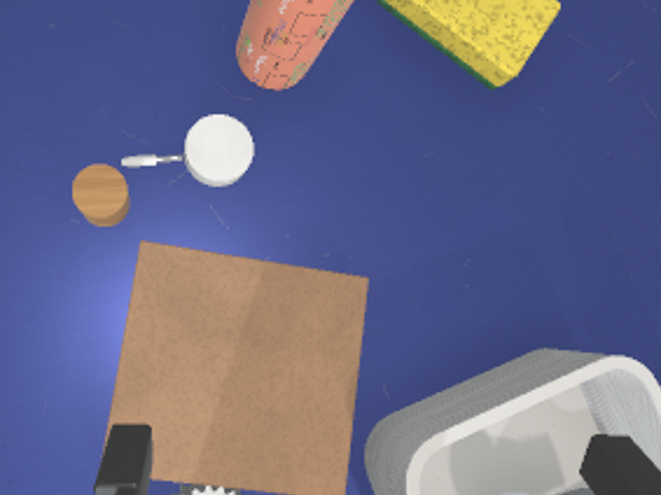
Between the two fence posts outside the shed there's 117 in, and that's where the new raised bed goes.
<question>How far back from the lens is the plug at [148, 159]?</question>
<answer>roughly 14 in</answer>
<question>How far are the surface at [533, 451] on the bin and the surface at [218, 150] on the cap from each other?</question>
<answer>roughly 12 in</answer>
